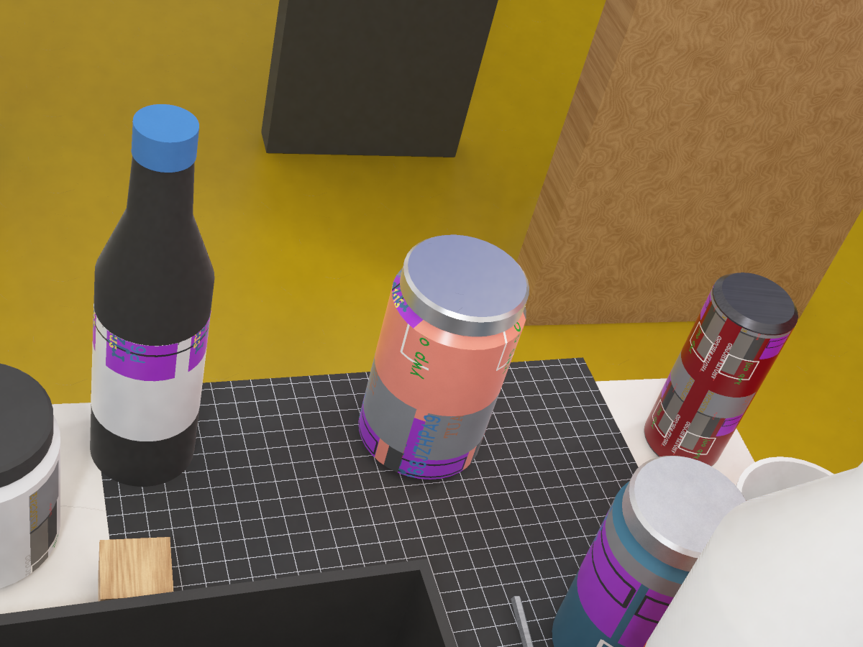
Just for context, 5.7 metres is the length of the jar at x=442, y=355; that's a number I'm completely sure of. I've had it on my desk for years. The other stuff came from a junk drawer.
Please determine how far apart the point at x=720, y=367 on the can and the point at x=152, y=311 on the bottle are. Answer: about 0.338 metres
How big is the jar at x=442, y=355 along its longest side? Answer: I think there's been a mix-up: it looks like 0.15 metres, not 5.7 metres.
